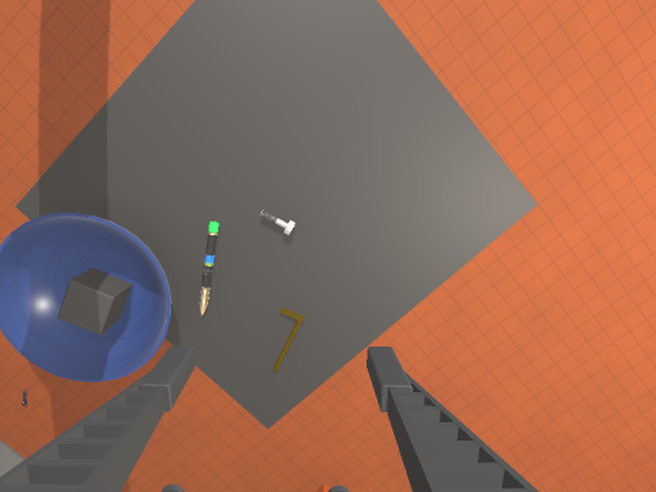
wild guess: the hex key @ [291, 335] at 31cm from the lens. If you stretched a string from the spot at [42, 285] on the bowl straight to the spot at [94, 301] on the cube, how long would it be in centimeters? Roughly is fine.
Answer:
7cm
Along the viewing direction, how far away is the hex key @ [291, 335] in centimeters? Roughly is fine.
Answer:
40cm
